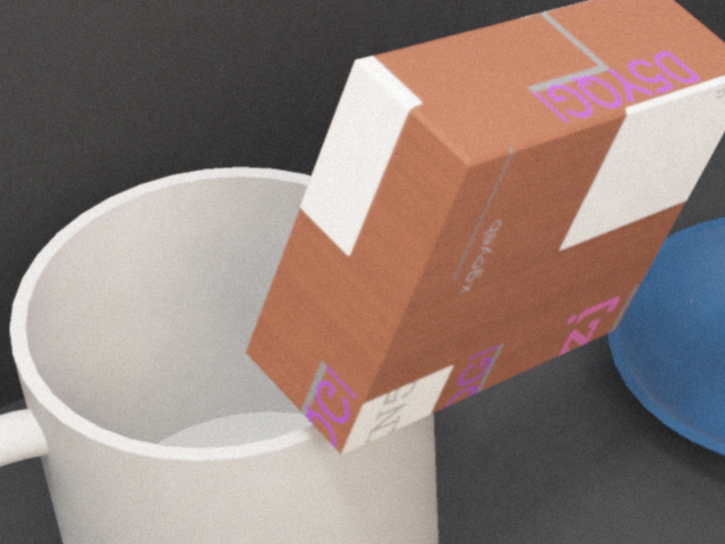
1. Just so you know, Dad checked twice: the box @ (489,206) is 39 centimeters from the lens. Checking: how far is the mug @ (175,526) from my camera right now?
46.1 centimeters.
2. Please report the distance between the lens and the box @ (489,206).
I'll go with the given 39 centimeters.
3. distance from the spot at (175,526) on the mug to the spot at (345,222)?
10.2 centimeters
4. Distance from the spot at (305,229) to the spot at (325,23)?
17 centimeters
